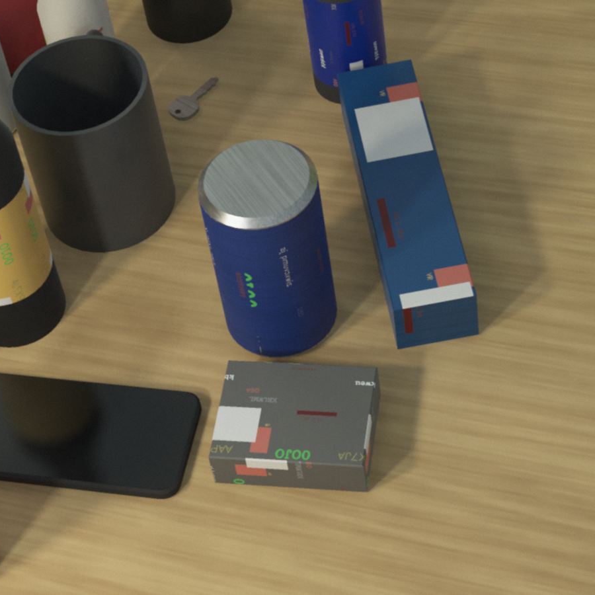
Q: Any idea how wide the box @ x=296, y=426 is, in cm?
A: roughly 8.8 cm
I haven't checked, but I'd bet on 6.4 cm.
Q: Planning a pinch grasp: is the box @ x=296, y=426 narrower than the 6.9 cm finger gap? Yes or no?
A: no
